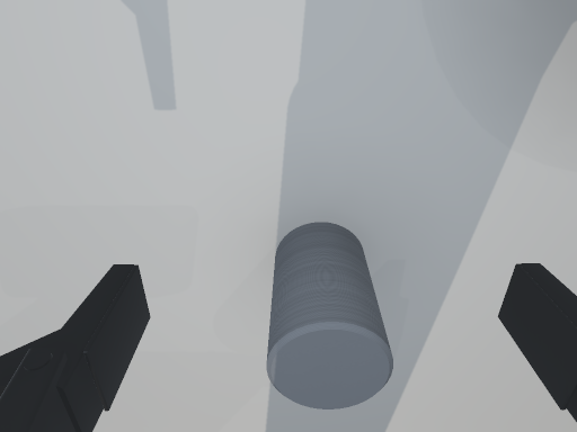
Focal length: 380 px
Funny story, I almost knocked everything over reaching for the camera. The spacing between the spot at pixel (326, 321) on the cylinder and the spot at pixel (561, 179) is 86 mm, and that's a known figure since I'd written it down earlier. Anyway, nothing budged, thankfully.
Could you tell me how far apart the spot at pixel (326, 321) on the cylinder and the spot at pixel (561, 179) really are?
86 mm
